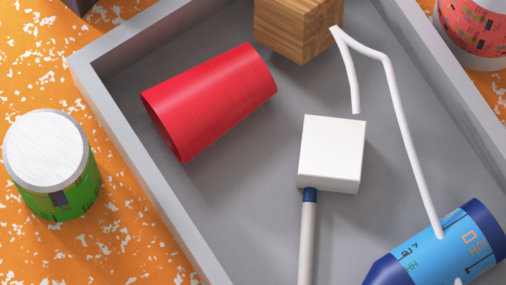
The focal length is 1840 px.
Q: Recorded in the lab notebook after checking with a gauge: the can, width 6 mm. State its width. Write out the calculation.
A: 6 mm can't be right, so I'll go by the picture.
Depth ≈ 139.7 cm
Opposite edges: (14, 184), (90, 146)
Size in the image = √((90 - 14)² + (184 - 146)²) = 85 px
Physical size = depth · size in the image / focal length = 139.7 · 85 / 1840 = 6.5 cm
